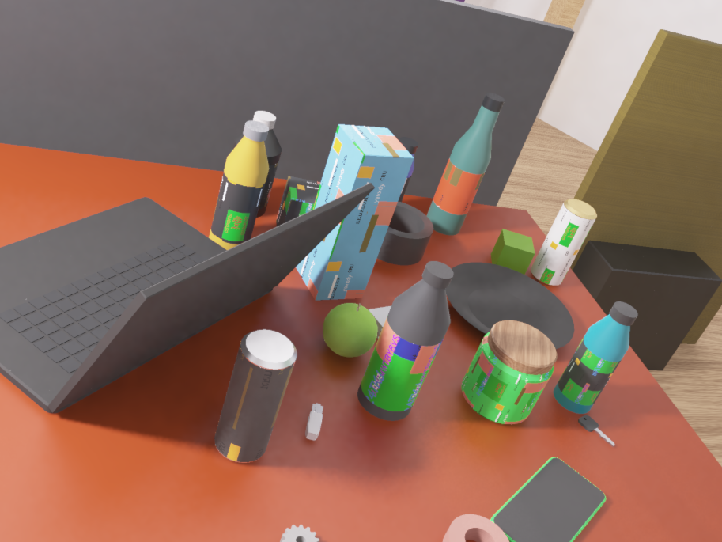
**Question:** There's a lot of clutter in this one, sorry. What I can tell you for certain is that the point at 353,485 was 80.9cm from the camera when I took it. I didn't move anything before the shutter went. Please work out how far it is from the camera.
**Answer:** 80.9cm.

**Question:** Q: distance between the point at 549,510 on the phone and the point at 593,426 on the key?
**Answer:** ~18.2cm.

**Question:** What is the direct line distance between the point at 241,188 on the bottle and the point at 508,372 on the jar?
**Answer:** ~40.4cm.

